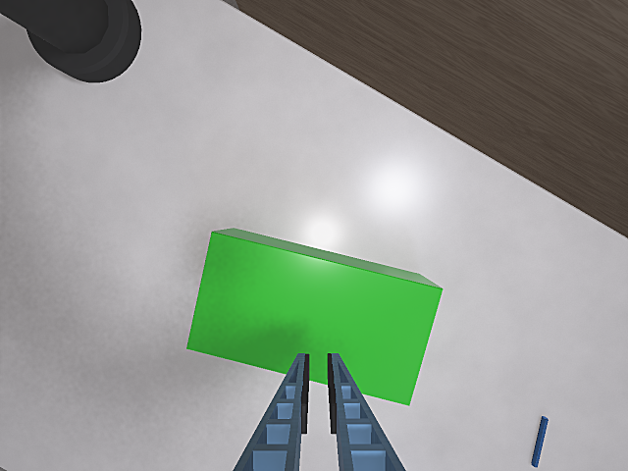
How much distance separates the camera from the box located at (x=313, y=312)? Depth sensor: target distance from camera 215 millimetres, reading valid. 215 millimetres
